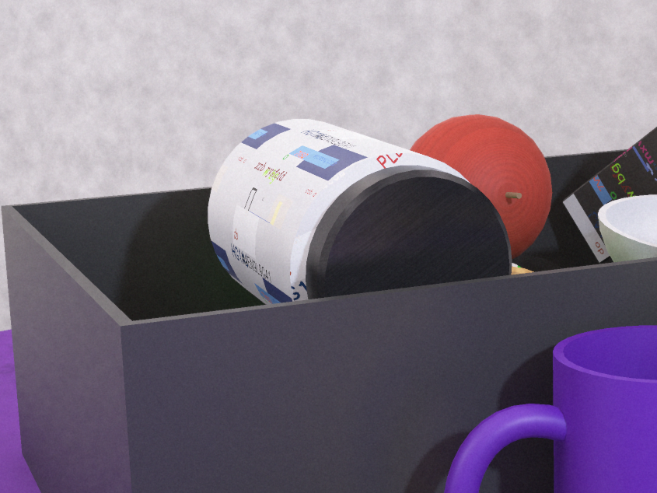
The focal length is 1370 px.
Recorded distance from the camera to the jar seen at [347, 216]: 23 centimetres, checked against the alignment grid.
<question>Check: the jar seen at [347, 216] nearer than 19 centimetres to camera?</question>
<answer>no</answer>
